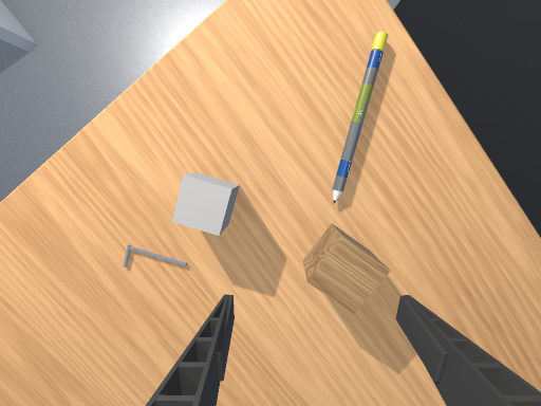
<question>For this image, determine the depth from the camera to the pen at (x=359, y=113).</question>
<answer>214 mm</answer>
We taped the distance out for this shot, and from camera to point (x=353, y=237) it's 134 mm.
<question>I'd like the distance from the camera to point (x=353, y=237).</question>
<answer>134 mm</answer>
